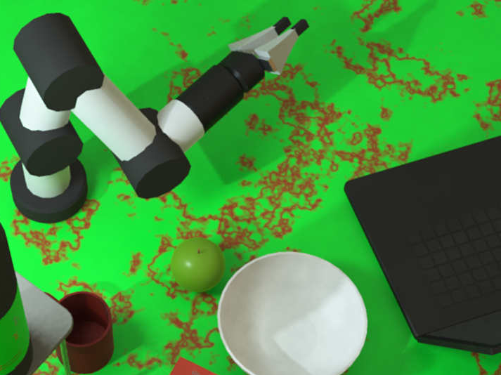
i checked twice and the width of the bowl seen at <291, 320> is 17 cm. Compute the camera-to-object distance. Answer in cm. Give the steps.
Actual size = 17.0 cm (as stated)
Edges: (240, 268), (343, 371)
Size in the image = sqrt((343 - 240)^2 + (371 - 268)^2) = 146 px
Focal length: about 1210 px
Distance = focal length * actual size / size in the image = 1210 * 17.0 / 146 = 140.9 cm
